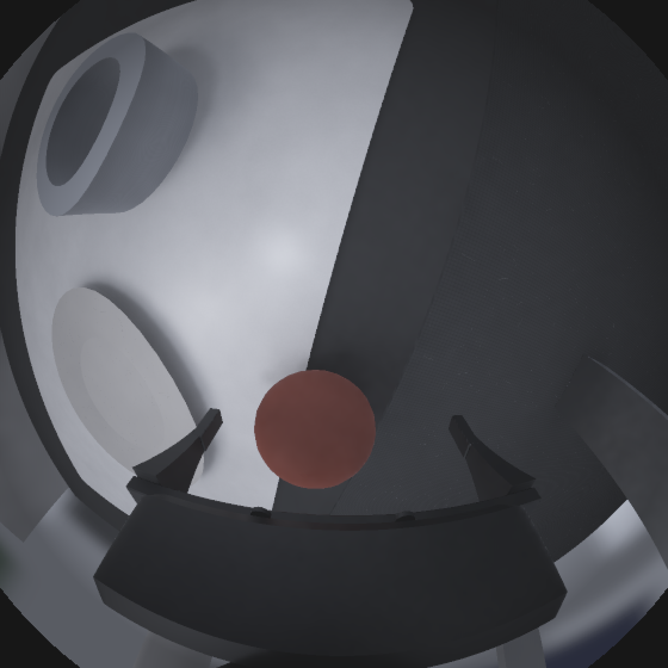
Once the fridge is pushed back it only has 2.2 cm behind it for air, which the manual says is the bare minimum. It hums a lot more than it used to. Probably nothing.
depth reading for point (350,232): 11 cm
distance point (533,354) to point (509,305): 25 cm
